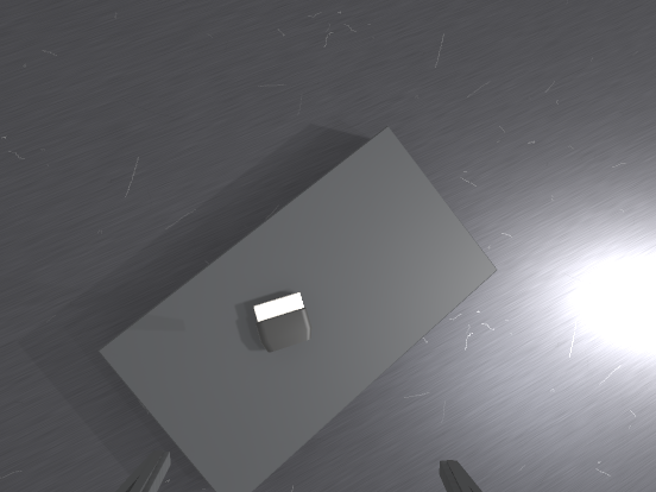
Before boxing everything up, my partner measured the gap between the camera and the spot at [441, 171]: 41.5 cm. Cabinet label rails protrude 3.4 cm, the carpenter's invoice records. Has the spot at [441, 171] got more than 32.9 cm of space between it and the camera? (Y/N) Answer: Y
